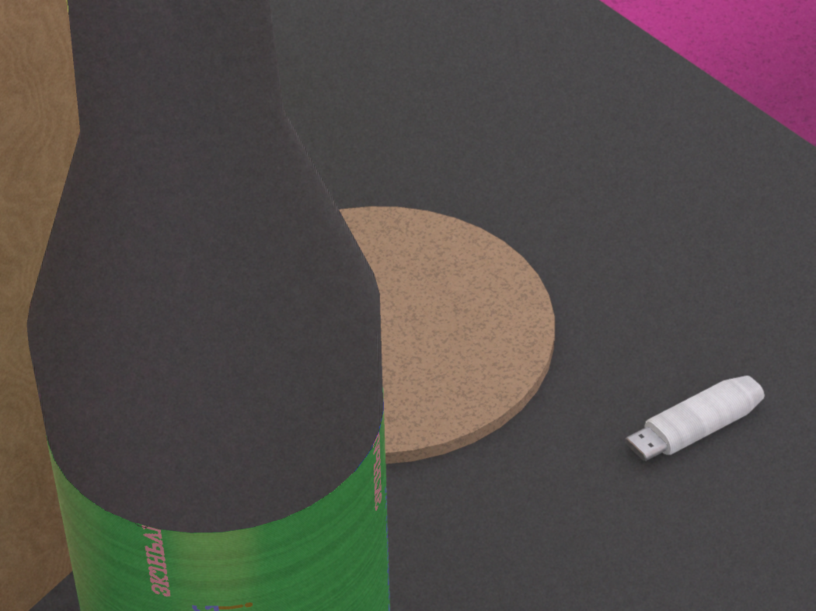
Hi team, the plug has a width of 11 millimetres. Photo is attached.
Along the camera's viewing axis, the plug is 527 millimetres out.
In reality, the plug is 11 millimetres wide.
